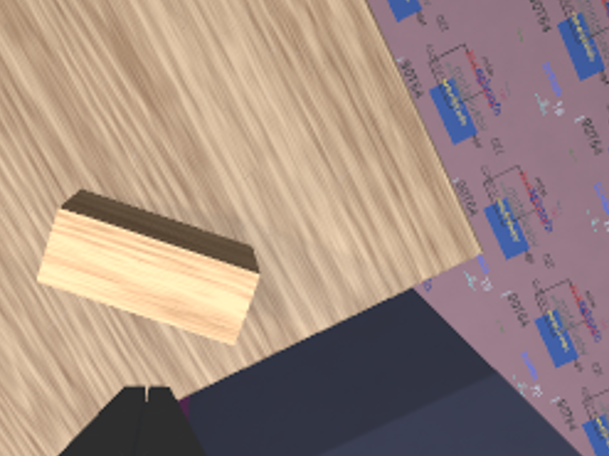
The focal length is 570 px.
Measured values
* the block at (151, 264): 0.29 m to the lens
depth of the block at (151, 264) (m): 0.29
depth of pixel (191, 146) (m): 0.33
